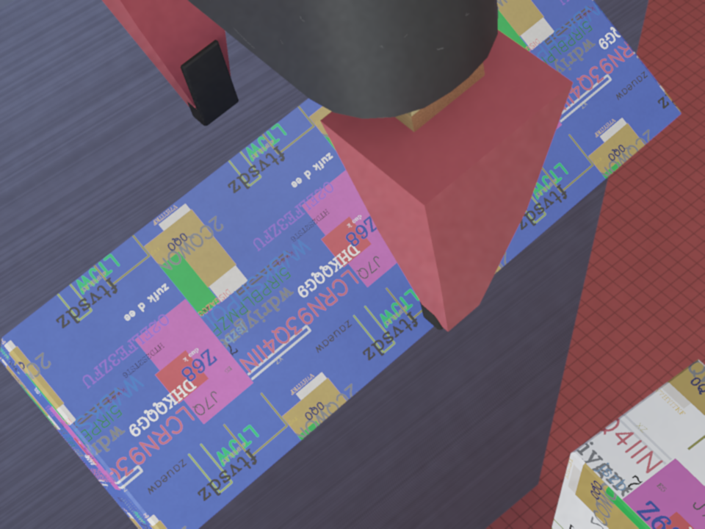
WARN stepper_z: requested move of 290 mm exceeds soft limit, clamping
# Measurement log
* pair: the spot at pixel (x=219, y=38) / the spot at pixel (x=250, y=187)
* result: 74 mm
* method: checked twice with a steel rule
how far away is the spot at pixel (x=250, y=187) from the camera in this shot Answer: 538 mm
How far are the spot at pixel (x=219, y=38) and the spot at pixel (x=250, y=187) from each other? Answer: 74 mm
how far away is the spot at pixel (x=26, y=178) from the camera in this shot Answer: 979 mm
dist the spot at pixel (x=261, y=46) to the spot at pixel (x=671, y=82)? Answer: 2428 mm
